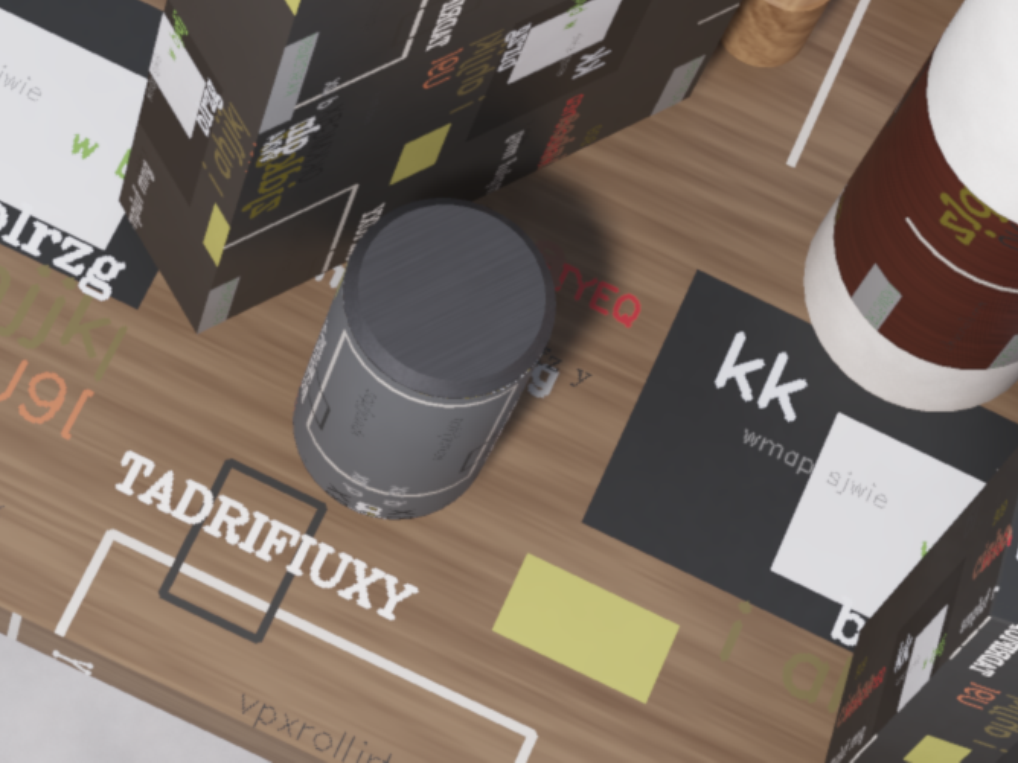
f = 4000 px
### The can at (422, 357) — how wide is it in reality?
Maybe 6 cm.

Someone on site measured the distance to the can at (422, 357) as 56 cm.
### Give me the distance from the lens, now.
According to the information above, 56 cm.

